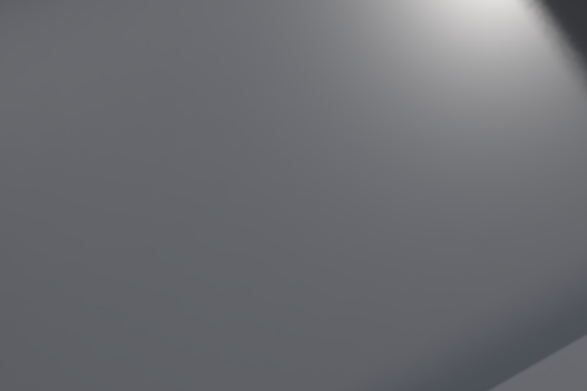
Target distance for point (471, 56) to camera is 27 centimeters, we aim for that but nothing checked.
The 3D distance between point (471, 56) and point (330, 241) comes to 4 centimeters.
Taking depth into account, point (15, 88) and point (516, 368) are 8 centimeters apart.
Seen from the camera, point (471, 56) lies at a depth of 23 centimeters.
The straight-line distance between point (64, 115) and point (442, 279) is 6 centimeters.
